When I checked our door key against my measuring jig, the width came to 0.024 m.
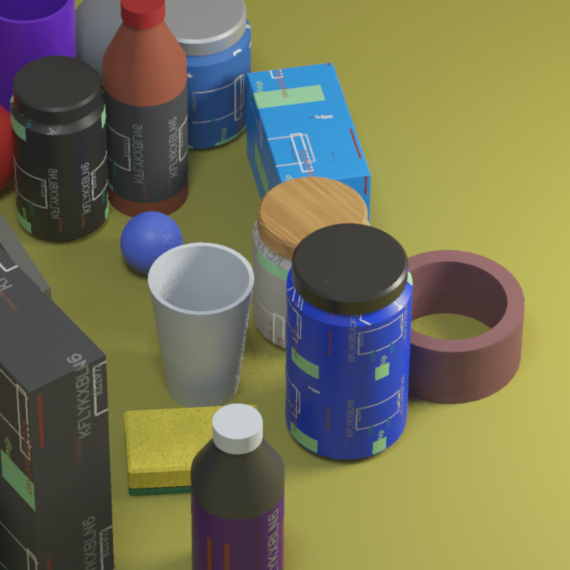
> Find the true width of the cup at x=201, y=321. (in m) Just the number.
0.06
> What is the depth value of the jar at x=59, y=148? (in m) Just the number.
2.35
